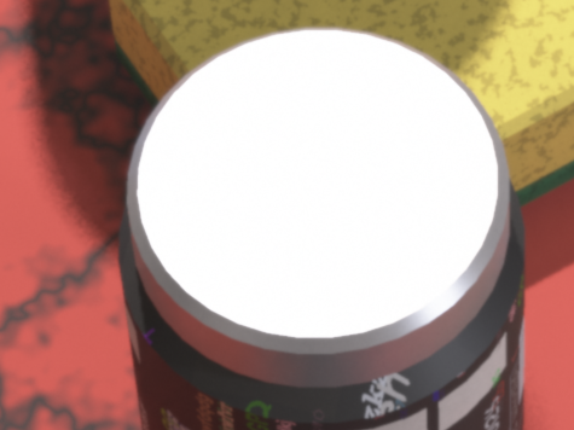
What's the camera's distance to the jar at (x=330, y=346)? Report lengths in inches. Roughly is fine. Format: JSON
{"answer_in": 29}
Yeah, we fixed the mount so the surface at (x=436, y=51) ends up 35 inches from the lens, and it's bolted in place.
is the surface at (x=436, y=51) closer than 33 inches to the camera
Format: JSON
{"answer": false}
